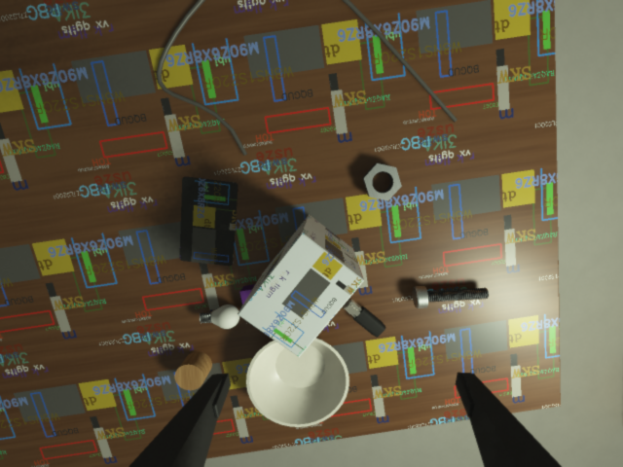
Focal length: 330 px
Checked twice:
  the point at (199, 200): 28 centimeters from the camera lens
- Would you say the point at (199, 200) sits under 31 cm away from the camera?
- Yes
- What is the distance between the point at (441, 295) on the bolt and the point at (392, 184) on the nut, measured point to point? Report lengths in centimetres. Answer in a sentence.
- As the crow flies, the point at (441, 295) on the bolt to the point at (392, 184) on the nut is 10.4 cm.
